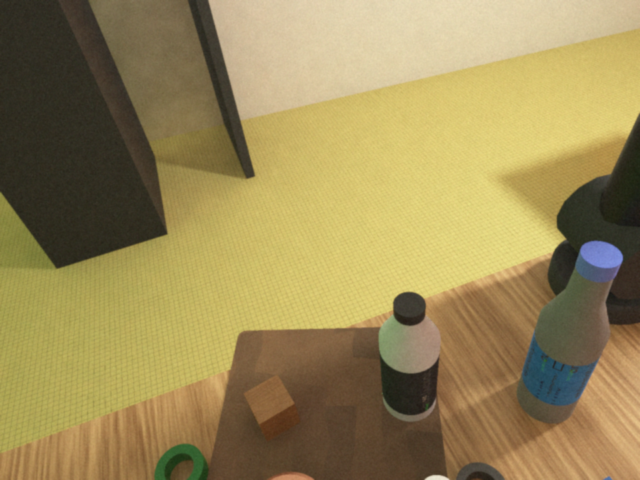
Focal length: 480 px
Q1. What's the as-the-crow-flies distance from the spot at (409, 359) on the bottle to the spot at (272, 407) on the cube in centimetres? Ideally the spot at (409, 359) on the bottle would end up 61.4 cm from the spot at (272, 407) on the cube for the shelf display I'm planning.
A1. 16.9 cm

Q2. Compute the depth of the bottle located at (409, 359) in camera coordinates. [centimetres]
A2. 45.8 cm

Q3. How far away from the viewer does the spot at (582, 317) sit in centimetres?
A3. 41.4 cm

